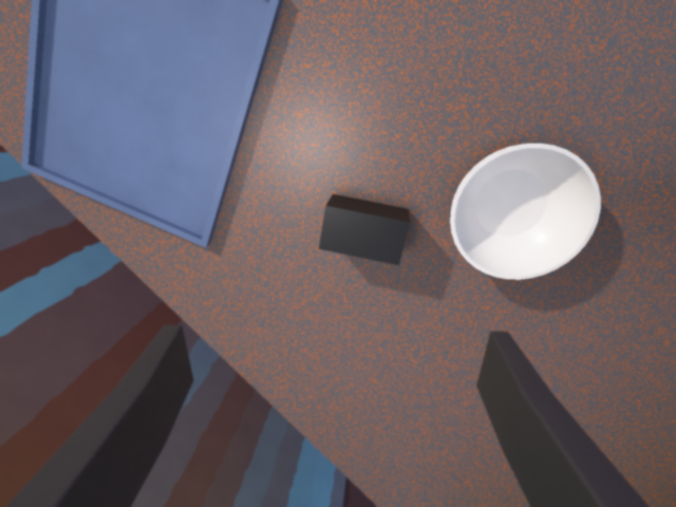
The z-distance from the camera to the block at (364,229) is 328 millimetres.
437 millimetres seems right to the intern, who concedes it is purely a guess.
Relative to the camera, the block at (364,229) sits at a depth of 328 millimetres.
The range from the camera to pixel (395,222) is 322 millimetres.
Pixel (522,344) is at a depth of 397 millimetres.
